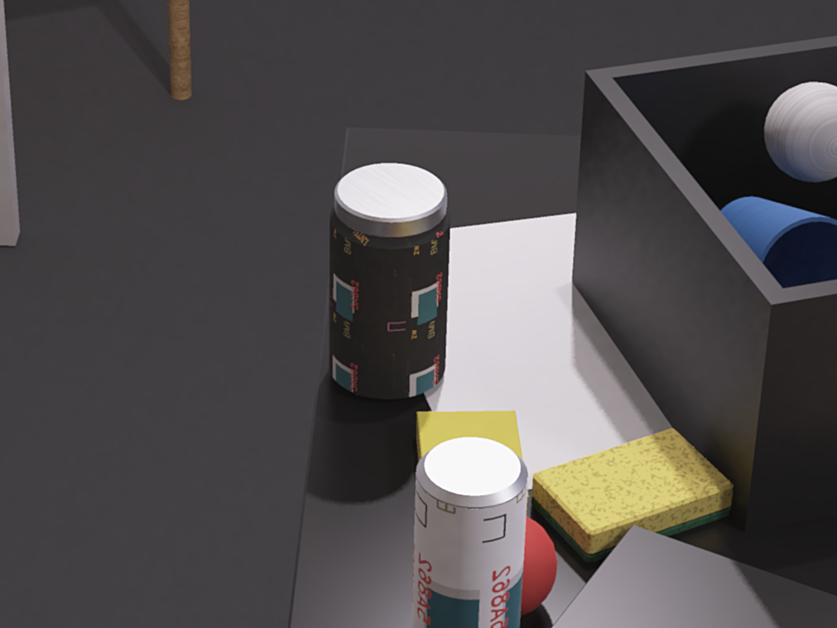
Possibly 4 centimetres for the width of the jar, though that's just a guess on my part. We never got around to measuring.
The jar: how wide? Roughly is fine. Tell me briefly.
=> Just about 8 centimetres.
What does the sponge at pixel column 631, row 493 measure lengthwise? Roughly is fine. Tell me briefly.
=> around 11 centimetres
